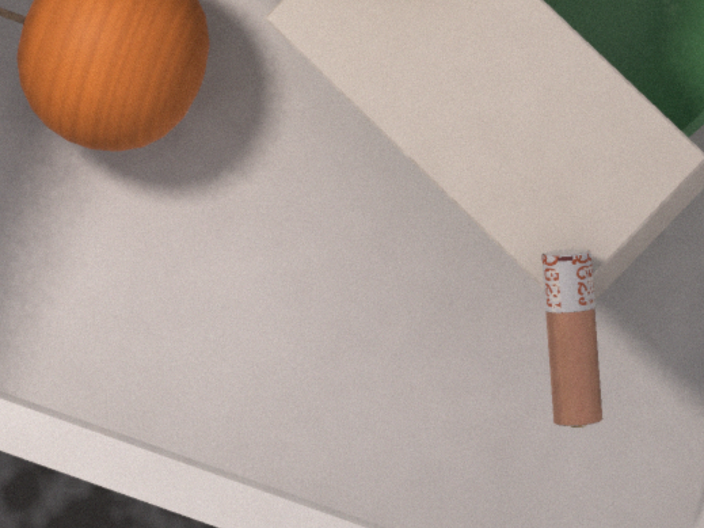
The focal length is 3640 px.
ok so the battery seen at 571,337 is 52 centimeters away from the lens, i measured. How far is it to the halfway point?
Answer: 26 centimeters
